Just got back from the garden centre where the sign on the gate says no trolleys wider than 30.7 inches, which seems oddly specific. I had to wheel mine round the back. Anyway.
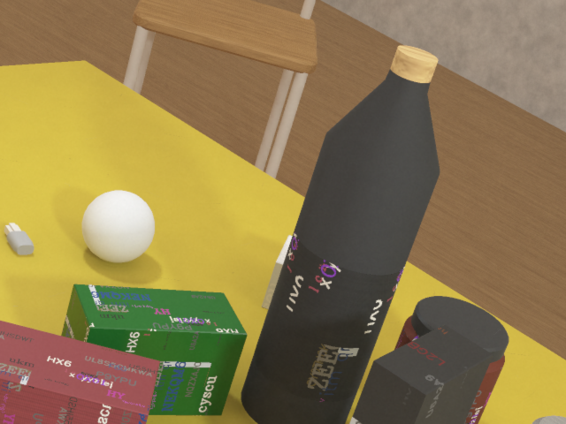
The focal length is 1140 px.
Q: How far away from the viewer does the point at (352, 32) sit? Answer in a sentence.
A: The camera is separated from the point at (352, 32) by 190.1 inches.
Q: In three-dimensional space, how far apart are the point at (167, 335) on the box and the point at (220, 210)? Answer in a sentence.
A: From the point at (167, 335) on the box to the point at (220, 210) it is 15.8 inches.
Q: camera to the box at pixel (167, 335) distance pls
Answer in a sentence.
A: Along the camera's viewing axis, the box at pixel (167, 335) is 32.7 inches out.
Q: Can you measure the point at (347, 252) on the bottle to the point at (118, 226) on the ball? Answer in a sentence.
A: Going straight from the point at (347, 252) on the bottle to the point at (118, 226) on the ball covers 10.9 inches.
